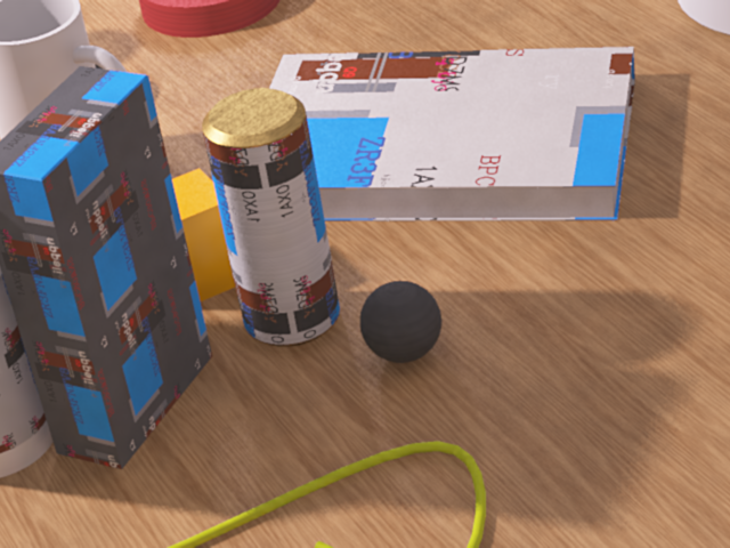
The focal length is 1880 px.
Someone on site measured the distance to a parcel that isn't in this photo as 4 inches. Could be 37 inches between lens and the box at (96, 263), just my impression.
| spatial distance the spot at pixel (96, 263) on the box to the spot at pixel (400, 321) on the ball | 6 inches |
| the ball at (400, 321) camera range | 38 inches |
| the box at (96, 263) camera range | 35 inches |
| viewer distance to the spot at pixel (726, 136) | 44 inches |
